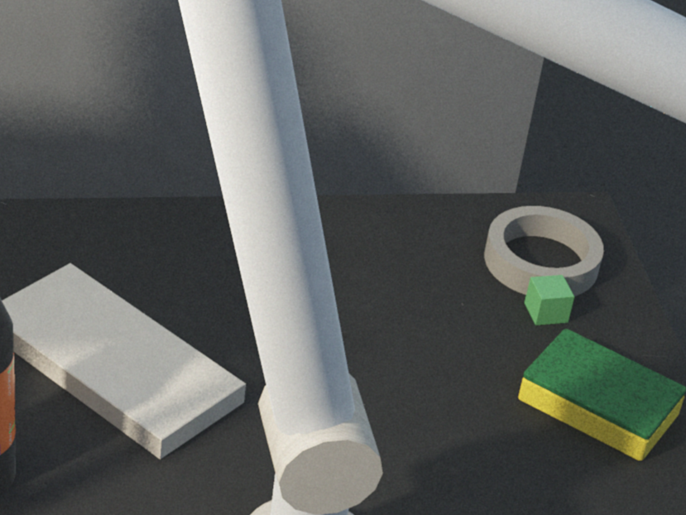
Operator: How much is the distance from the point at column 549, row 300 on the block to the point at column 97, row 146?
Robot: 588 mm.
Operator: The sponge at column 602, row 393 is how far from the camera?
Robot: 1343 mm.
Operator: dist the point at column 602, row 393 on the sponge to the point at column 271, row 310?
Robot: 416 mm.
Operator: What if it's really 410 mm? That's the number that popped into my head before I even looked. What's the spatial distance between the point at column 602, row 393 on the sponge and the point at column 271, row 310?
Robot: 416 mm.
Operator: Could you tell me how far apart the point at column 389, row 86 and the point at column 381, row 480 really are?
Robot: 639 mm.
